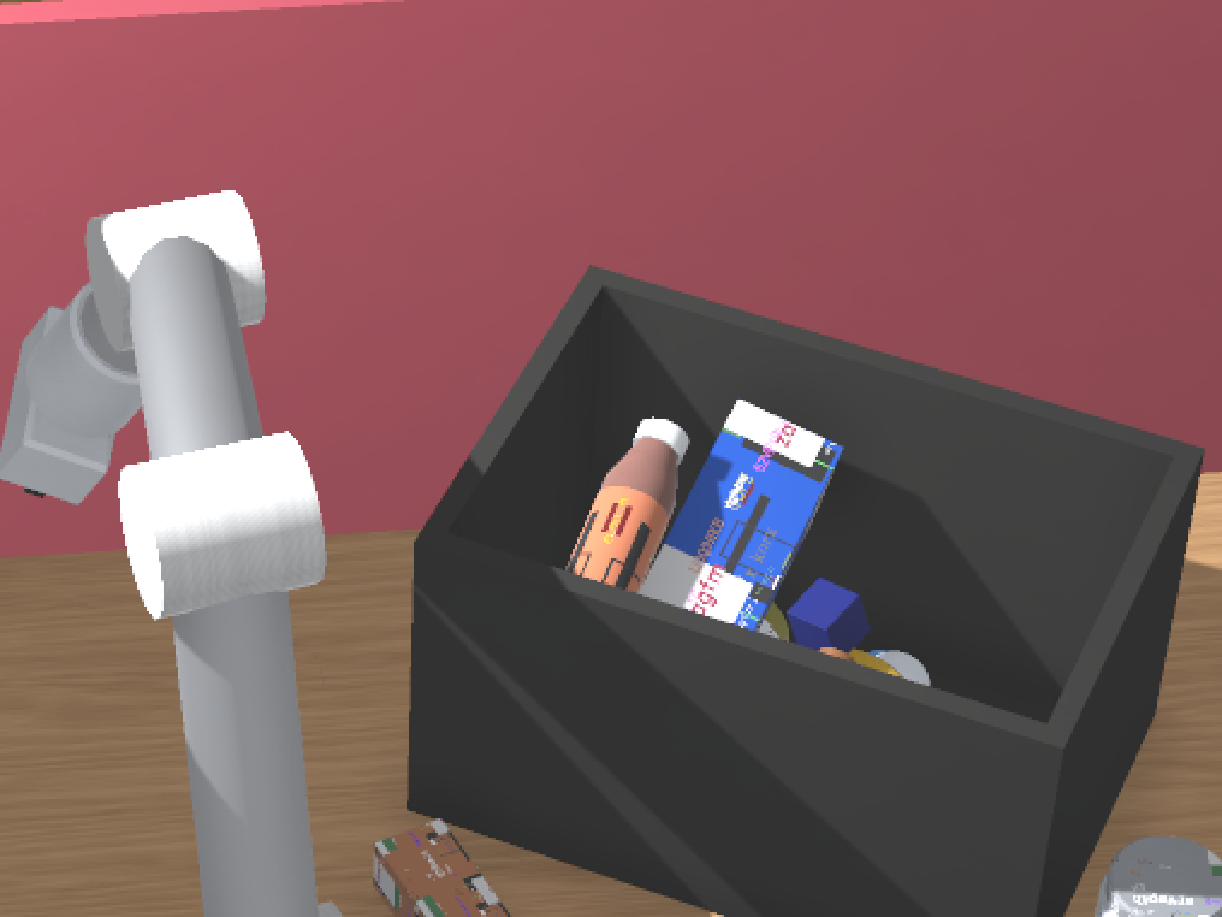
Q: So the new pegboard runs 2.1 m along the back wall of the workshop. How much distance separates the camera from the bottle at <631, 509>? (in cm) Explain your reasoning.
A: Actual span ≈ 4.1 cm
Opposite edges: (600, 488), (666, 517)
Apparent span = √((666 − 600)² + (517 − 488)²) = 72 px
Focal length ≈ 4720 px
Distance = focal length × actual span / apparent span = 4720 × 4.1 / 72 = 268.8 cm
